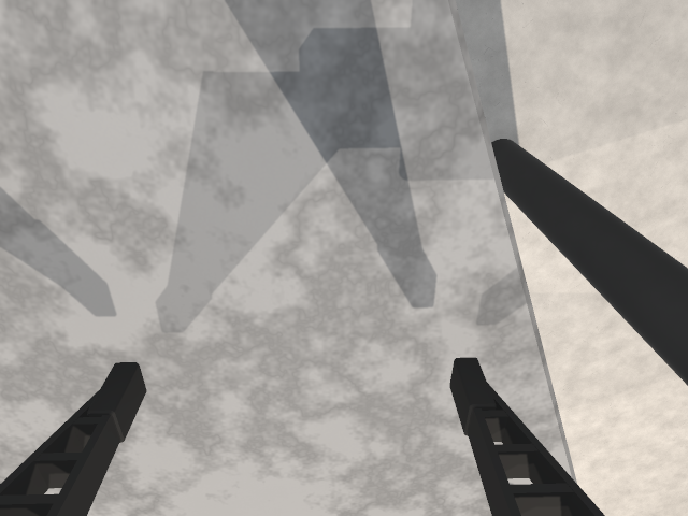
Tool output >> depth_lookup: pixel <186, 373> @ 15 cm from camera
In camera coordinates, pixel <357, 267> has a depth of 13 cm.
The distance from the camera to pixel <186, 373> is 15 cm.
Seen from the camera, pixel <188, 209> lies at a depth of 12 cm.
